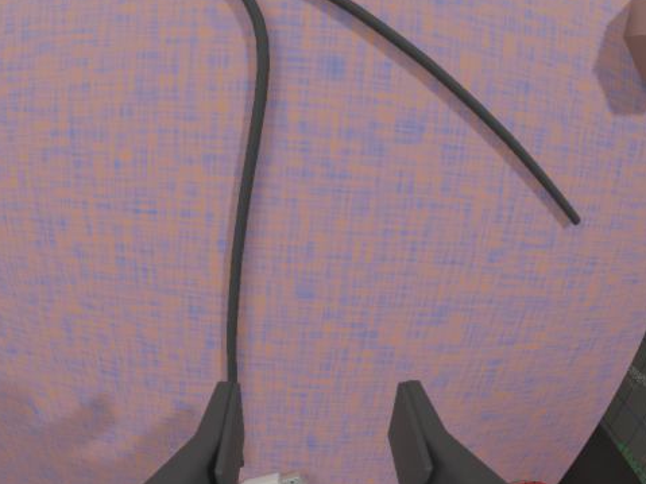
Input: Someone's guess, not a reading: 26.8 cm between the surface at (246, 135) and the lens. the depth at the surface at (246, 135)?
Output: roughly 13.7 cm
